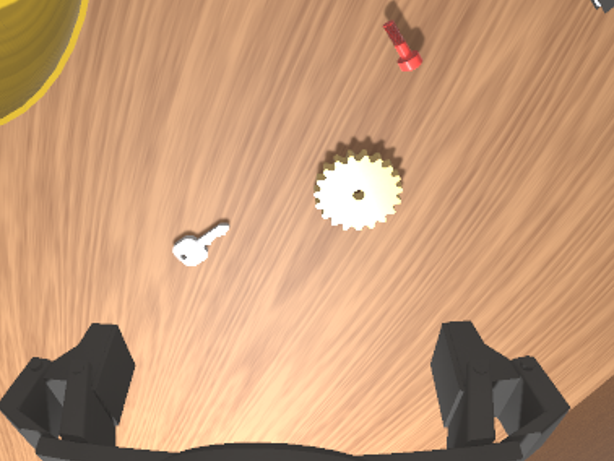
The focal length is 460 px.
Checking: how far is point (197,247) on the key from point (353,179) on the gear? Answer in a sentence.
A straight line from point (197,247) on the key to point (353,179) on the gear would be 0.1m long.
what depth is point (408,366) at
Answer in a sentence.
Seen from the camera, point (408,366) lies at a depth of 0.35m.
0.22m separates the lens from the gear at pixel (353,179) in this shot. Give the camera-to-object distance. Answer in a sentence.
Seen from the camera, the gear at pixel (353,179) lies at a depth of 0.22m.
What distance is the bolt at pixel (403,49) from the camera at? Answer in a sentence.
Measured from the camera, the bolt at pixel (403,49) is 0.18m away.
